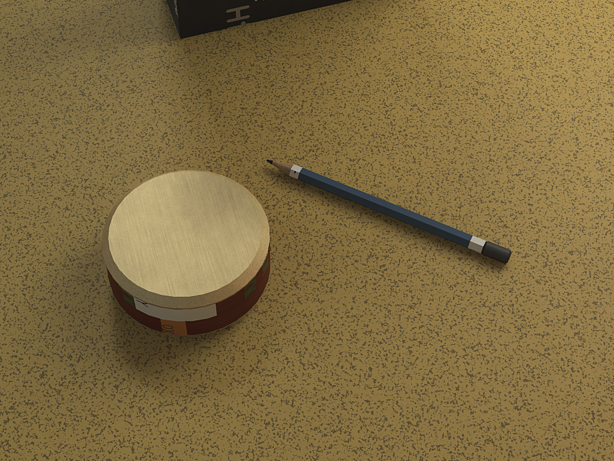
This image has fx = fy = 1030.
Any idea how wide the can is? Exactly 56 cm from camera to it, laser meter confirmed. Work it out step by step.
Distance = 56.0 cm (from the question)
Opposite edges: (102, 254), (269, 251)
Apparent size = sqrt((269 - 102)^2 + (254 - 251)^2) = 167 px
True size = distance * apparent size / focal length = 56.0 * 167 / 1030 = 9.1 cm
